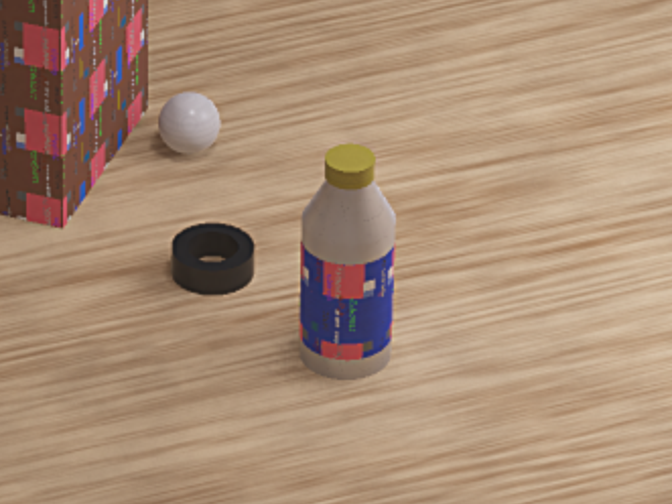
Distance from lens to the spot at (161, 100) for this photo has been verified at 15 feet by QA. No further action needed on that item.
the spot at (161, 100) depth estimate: 15 feet
